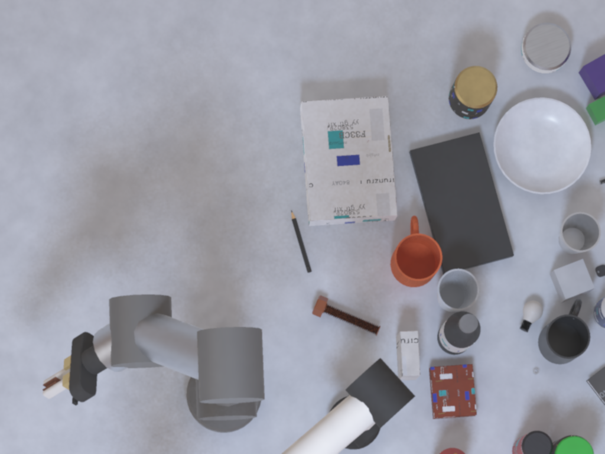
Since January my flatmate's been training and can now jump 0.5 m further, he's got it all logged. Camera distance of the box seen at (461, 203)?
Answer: 4.5 m
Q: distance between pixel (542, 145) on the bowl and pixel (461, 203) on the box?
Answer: 0.2 m
